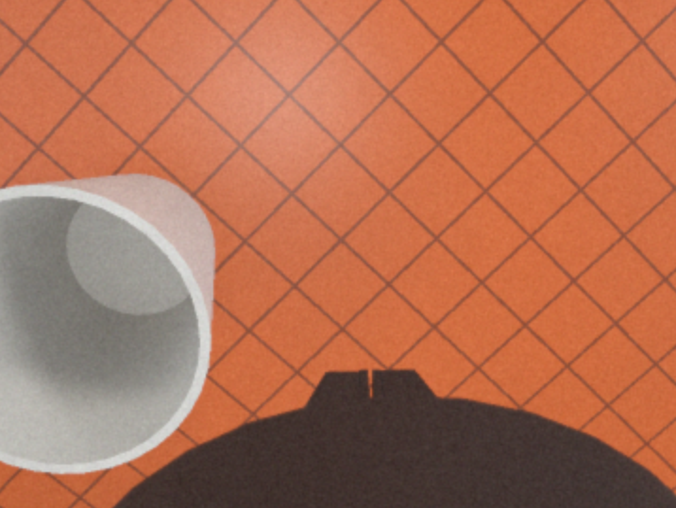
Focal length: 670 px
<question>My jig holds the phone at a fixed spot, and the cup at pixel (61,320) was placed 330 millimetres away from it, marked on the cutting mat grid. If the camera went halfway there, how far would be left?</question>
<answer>That comes to 165 millimetres.</answer>
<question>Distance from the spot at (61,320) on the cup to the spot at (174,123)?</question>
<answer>Straight line: 109 millimetres.</answer>
